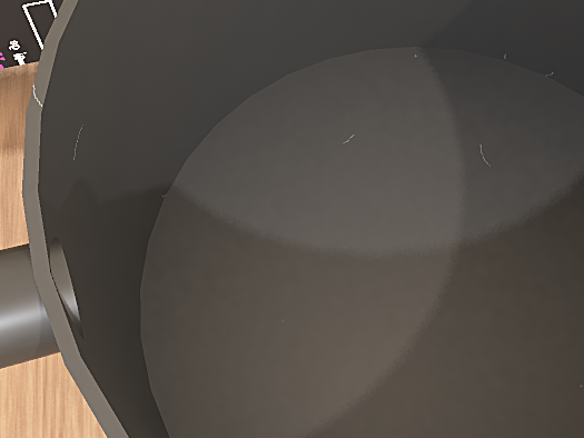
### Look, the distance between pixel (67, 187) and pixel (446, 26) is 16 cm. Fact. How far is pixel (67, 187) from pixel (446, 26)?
16 cm

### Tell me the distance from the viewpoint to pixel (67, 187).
about 17.3 cm

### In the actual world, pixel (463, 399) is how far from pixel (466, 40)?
about 12.4 cm

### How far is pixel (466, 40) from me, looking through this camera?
about 28.8 cm

